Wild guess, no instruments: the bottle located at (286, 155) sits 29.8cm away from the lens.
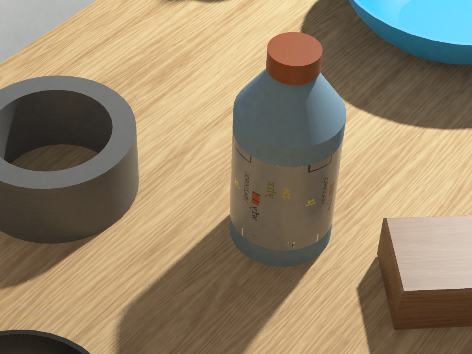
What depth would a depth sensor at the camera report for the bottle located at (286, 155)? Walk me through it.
Actual size ≈ 6.3 cm
Opposite edges: (232, 146), (341, 151)
Size in the image = sqrt((341 - 232)^2 + (151 - 146)^2) = 109 px
Focal length ≈ 1080 px
Distance from the camera = focal length * actual size / size in the image = 1080 * 6.3 / 109 = 62.4 cm
